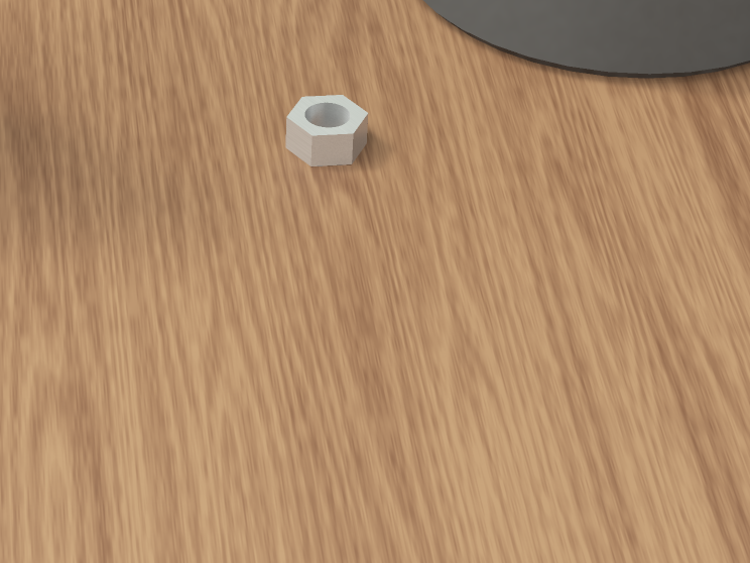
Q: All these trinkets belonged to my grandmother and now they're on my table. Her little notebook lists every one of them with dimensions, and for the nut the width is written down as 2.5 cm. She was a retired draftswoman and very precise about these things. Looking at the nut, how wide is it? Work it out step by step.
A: Actual size = 2.5 cm (from the question)
So the width is 2.5 cm.
